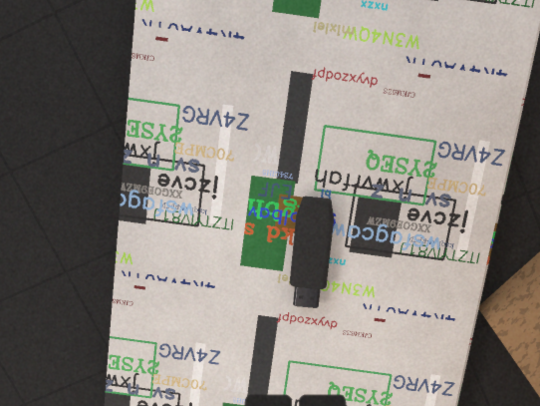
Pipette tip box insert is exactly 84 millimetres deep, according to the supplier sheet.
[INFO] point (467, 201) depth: 203 millimetres.
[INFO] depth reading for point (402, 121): 199 millimetres.
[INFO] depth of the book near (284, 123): 200 millimetres.
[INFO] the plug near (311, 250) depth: 204 millimetres.
